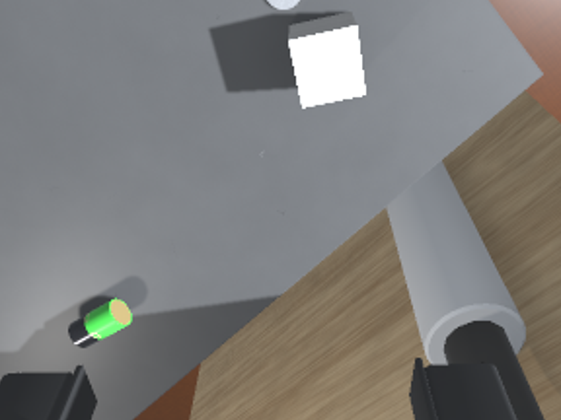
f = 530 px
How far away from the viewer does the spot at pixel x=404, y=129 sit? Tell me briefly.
385 mm, roughly.
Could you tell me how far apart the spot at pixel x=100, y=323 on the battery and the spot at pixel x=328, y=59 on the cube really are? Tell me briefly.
Somewhere around 288 mm.
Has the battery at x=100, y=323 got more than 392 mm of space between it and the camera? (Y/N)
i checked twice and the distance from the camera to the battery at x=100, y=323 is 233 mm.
N.
